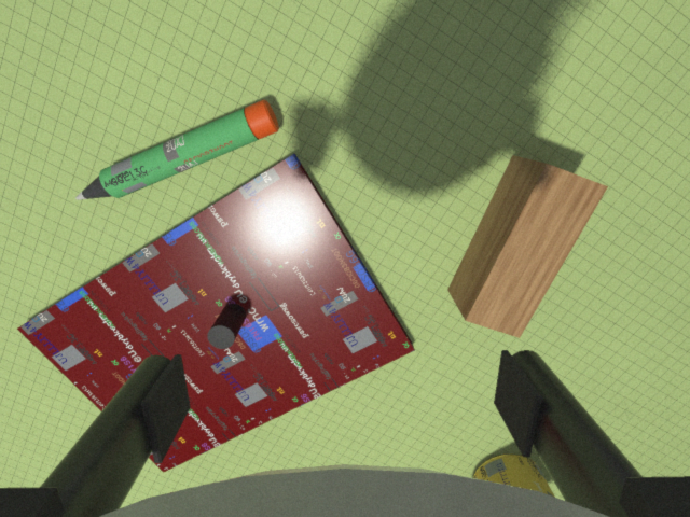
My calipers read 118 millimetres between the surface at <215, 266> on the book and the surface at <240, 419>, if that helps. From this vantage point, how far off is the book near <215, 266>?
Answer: approx. 235 millimetres
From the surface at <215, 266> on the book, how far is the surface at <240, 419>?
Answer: 118 millimetres
